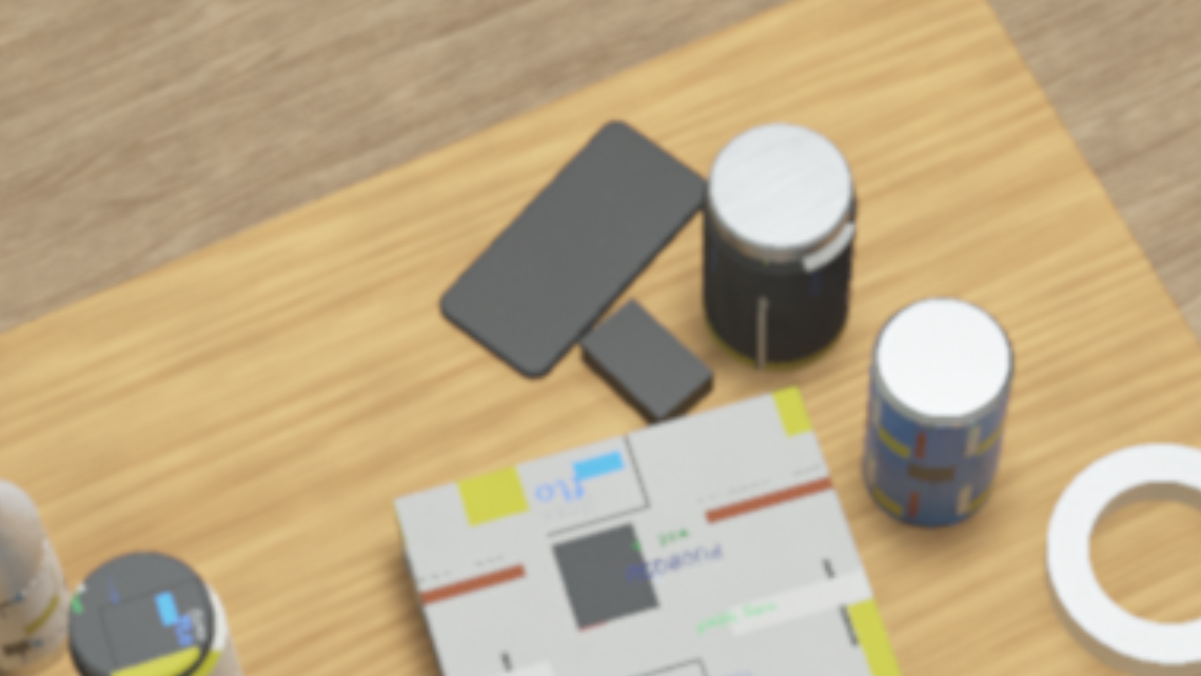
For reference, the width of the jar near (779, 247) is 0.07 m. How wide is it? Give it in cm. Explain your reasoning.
Actual size ≈ 7.0 cm, as given
No estimate is needed, so the answer is 7.0 cm.
